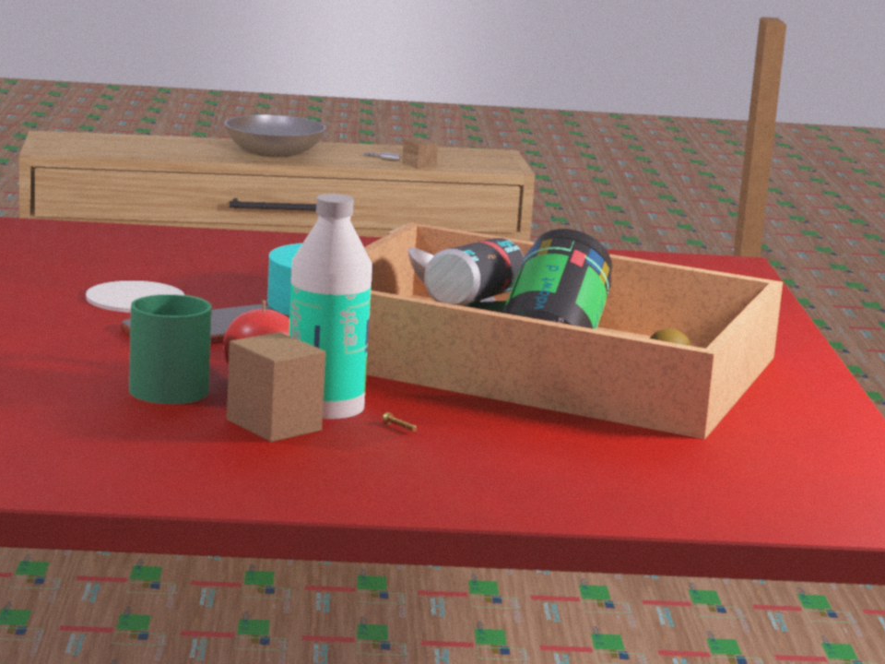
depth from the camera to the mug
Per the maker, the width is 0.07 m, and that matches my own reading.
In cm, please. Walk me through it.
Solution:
Real size = 7.0 cm (as stated)
Edge pixels: (130, 348), (210, 349)
Size in the image = sqrt((210 - 130)^2 + (349 - 348)^2) = 80 px
Focal length: about 2000 px
Distance = focal length * real size / size in the image = 2000 * 7.0 / 80 = 175.0 cm
